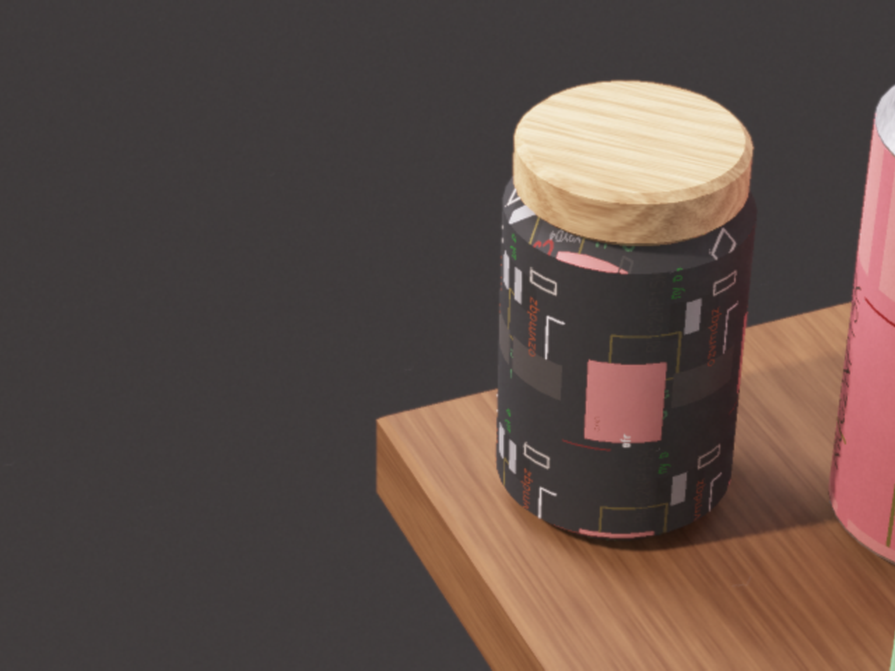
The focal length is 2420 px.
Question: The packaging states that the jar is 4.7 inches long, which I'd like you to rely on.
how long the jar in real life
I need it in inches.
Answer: 4.7 inches

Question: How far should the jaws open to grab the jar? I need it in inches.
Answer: 2.5 inches

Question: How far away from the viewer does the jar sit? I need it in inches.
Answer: 23.4 inches

